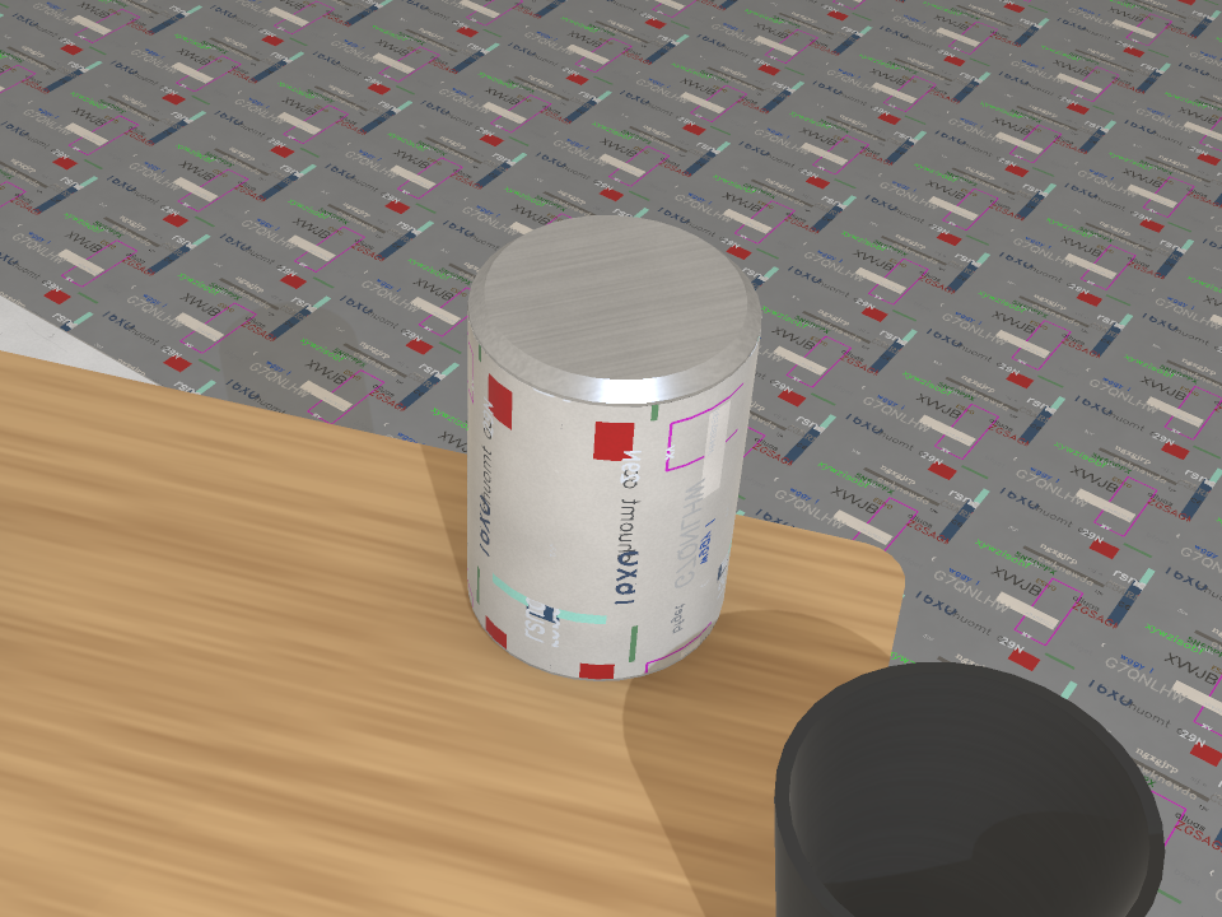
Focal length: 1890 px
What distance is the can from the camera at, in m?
around 0.456 m
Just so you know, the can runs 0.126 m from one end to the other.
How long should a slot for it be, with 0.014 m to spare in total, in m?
0.14 m
